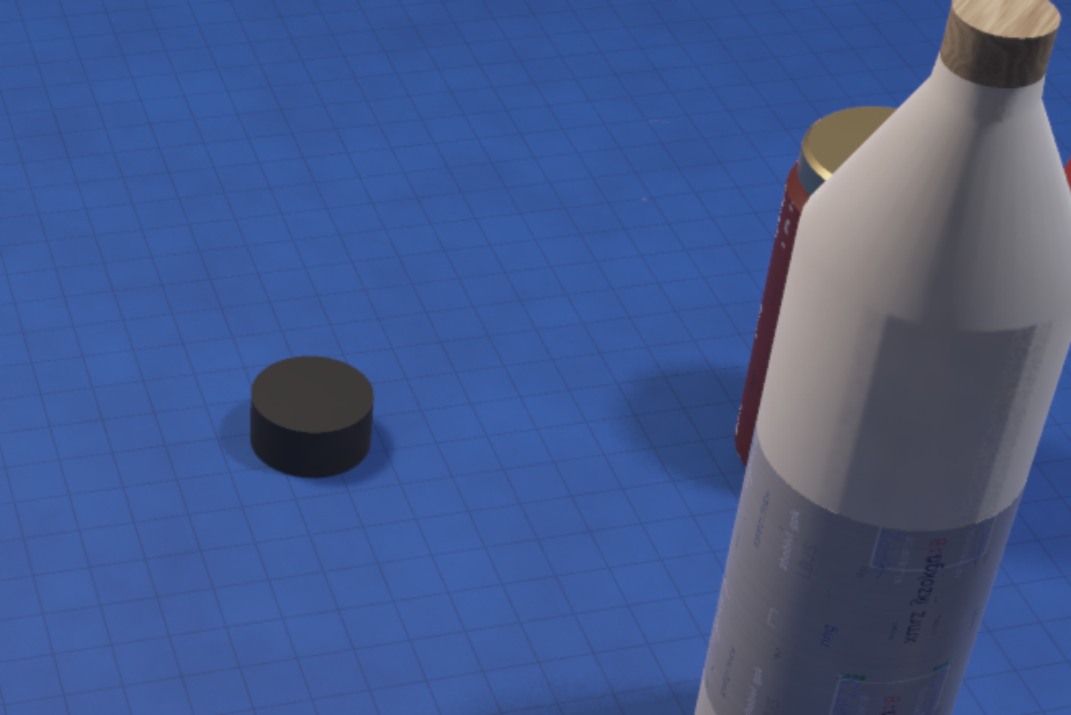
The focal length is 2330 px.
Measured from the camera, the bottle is 71cm away.
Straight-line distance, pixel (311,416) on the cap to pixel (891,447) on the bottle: 31cm.
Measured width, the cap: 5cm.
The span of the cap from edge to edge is 5cm.
